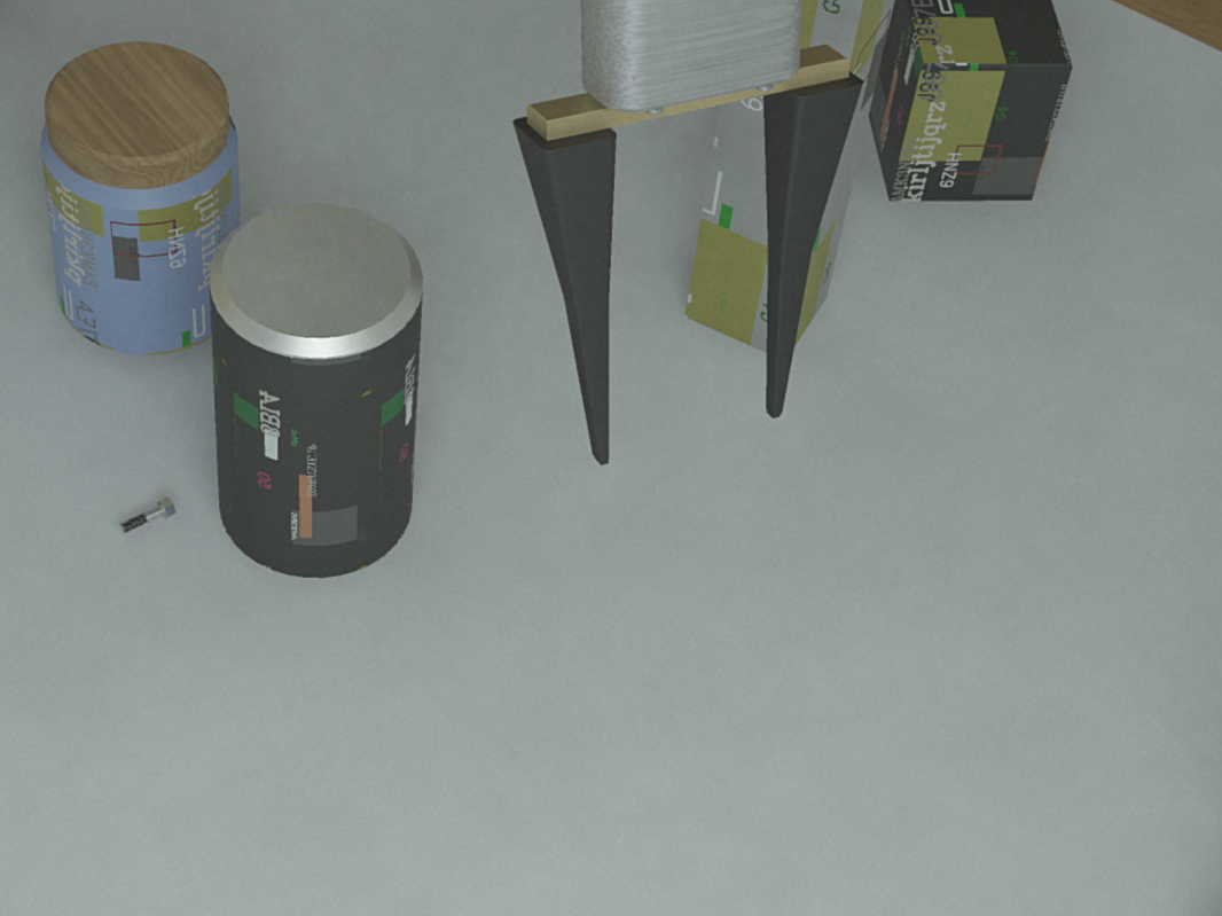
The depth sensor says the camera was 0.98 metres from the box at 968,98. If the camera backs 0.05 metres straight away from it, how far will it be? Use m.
1.03
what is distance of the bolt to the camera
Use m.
0.87
